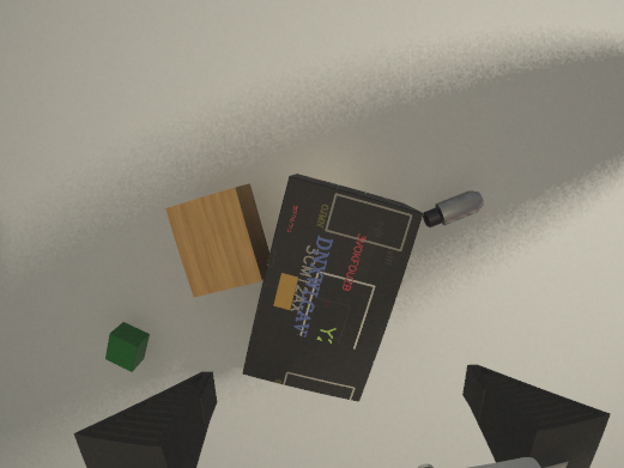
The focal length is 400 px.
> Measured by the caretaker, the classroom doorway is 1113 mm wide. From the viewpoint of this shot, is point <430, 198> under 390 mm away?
yes
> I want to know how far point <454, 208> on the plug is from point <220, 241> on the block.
about 184 mm
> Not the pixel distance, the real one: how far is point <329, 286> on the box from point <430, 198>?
about 125 mm
